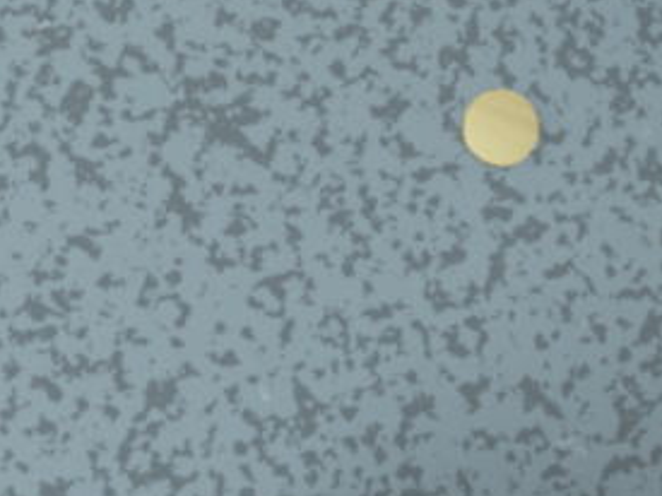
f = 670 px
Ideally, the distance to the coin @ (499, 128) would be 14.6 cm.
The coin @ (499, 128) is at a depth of 17.1 cm.
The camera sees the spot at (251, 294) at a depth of 16.8 cm.
